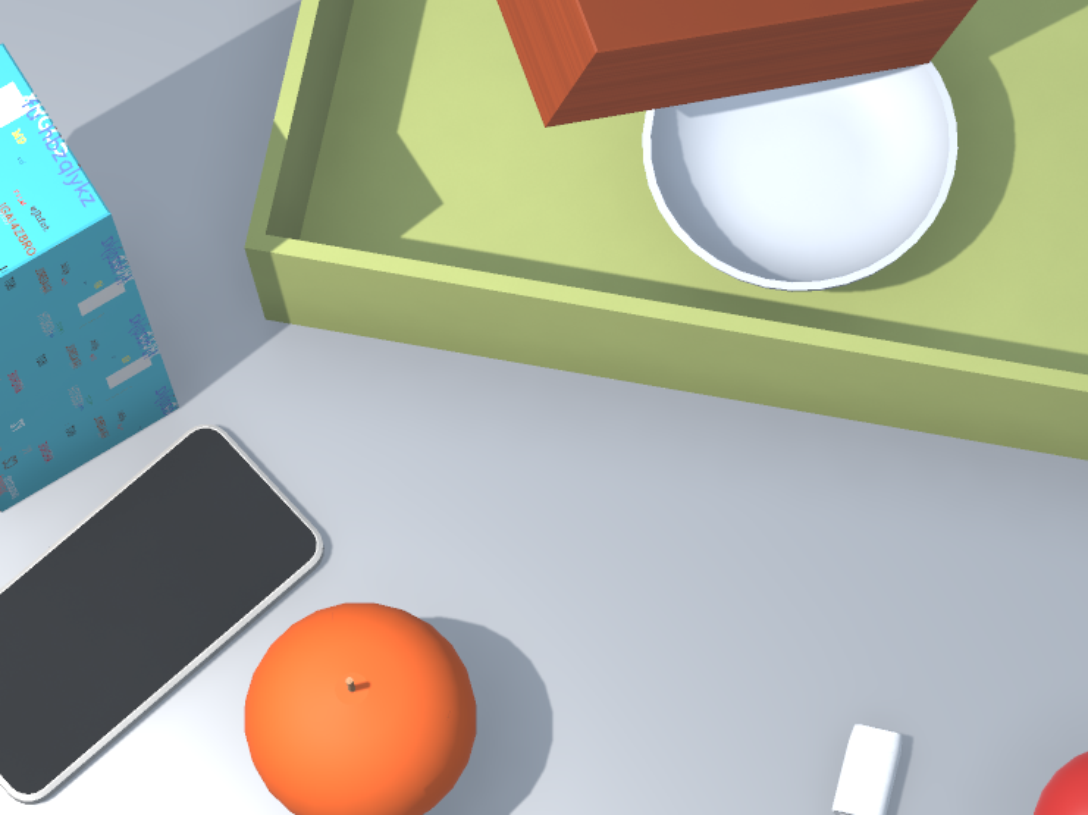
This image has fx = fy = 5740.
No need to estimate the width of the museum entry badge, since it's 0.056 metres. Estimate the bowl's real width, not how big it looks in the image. 0.11 metres
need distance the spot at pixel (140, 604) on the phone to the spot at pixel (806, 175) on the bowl 0.29 metres
